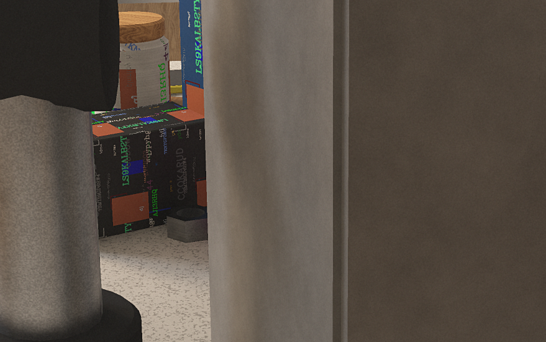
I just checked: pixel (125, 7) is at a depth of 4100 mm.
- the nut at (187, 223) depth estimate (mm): 699
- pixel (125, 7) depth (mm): 4100
